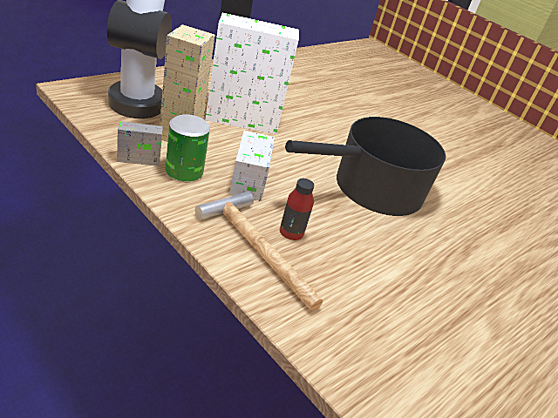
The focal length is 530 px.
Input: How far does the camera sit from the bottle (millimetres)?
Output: 908 mm.
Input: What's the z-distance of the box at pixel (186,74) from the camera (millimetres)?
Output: 1013 mm.
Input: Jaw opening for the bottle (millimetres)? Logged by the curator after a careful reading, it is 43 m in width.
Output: Roughly 43 mm. The 43 m figure must have the wrong number or unit.
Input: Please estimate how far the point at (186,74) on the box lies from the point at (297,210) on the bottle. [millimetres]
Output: 349 mm.
